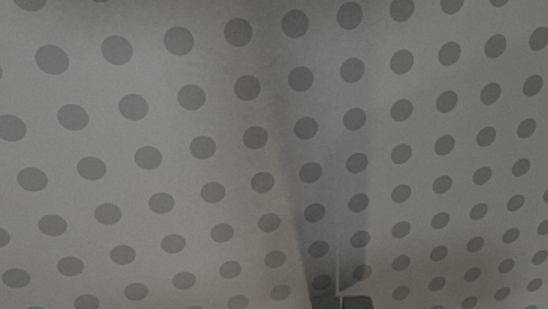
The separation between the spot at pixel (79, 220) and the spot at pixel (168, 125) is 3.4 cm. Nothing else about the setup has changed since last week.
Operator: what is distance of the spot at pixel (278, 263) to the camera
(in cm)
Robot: 12.6 cm
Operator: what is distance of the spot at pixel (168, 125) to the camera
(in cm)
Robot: 10.2 cm
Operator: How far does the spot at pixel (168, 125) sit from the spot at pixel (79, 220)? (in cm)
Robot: 3.4 cm
